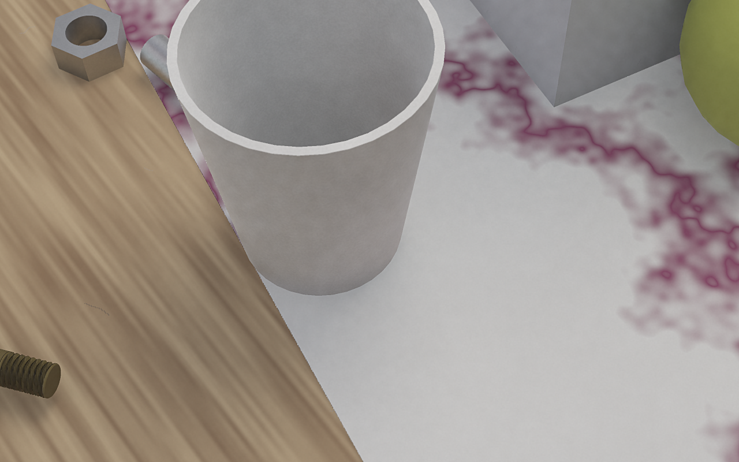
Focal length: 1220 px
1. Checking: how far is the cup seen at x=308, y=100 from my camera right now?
425 millimeters
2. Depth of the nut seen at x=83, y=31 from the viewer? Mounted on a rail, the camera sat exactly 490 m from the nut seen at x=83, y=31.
It looks closer to 487 millimeters, so I'd double-check that 490 m.
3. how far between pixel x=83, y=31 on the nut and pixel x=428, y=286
180 millimeters
